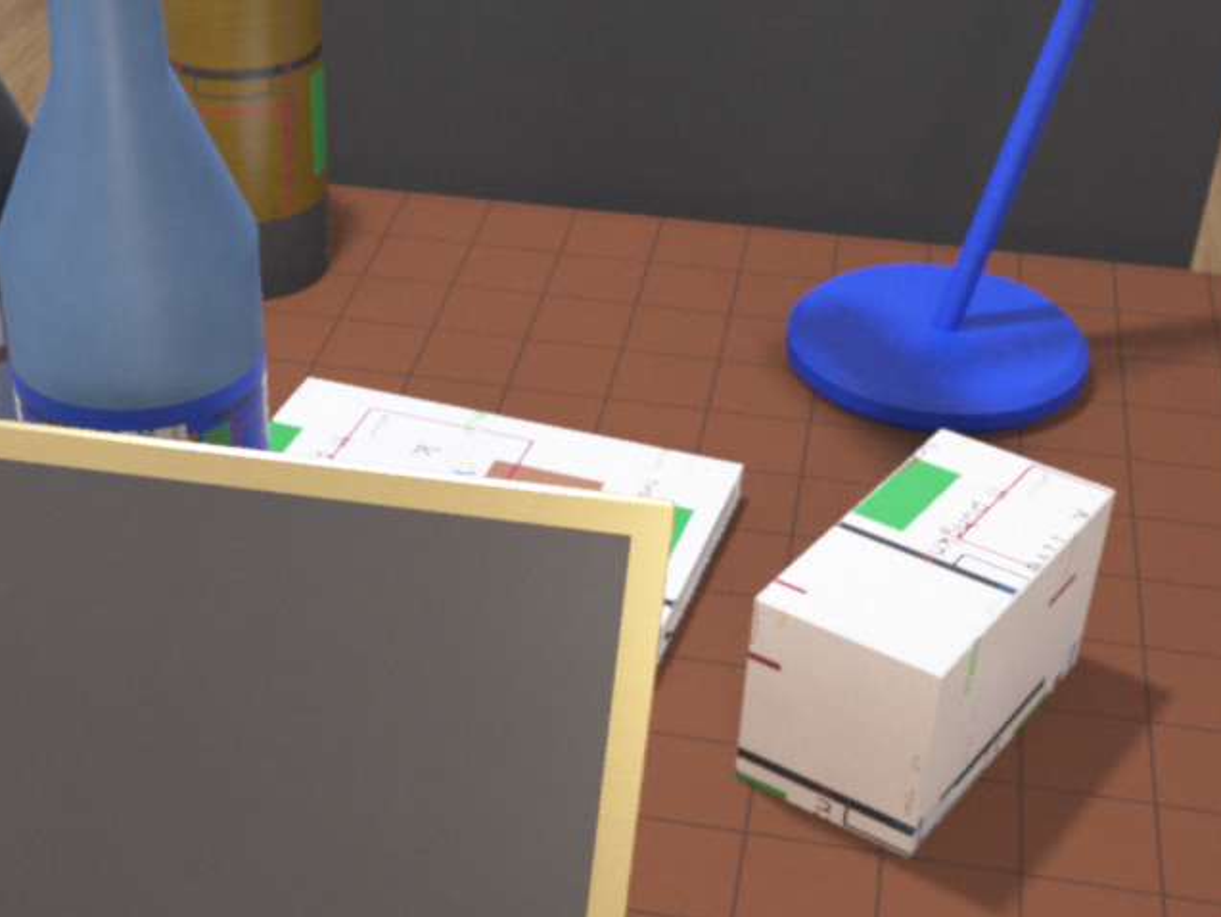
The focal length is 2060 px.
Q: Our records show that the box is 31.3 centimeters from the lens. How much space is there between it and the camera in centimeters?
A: 31.3 centimeters
